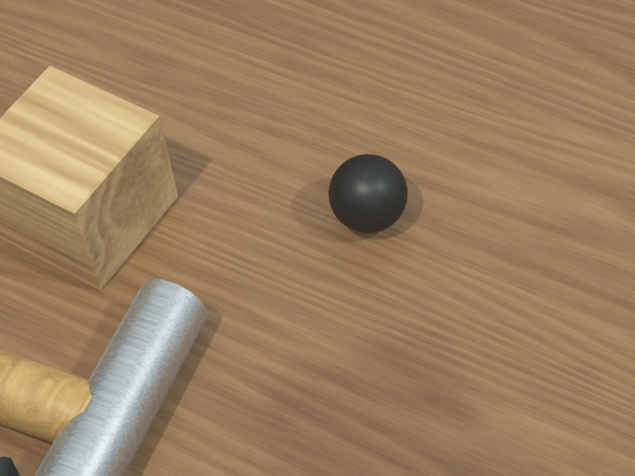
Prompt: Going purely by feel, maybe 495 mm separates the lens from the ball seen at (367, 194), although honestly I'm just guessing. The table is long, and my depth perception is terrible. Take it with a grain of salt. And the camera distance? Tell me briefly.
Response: 517 mm or so.

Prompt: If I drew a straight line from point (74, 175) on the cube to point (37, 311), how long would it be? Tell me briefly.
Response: Looks like 62 mm.

